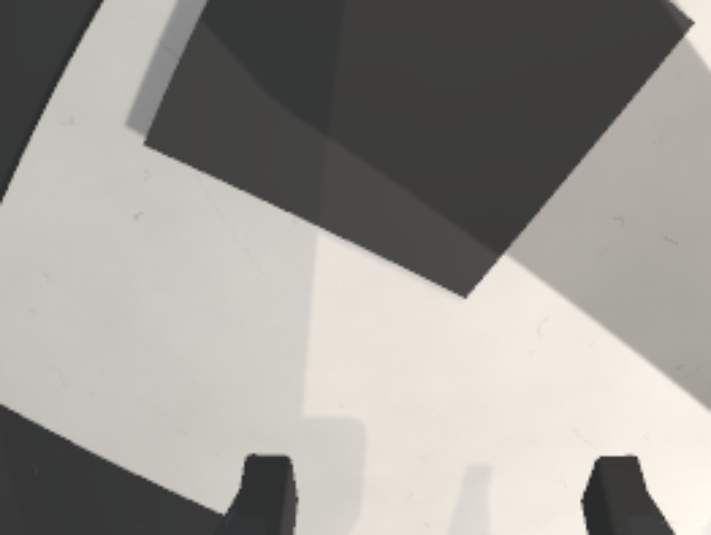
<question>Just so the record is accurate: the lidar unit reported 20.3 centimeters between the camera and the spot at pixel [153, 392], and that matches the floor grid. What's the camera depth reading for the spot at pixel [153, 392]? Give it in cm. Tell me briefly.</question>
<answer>20.3 centimeters from the camera.</answer>
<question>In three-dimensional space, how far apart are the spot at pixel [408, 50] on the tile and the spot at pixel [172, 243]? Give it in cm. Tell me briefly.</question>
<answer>It comes to 7.7 centimeters.</answer>
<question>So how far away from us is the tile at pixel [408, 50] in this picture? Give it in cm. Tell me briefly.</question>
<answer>It's 13.6 centimeters away.</answer>
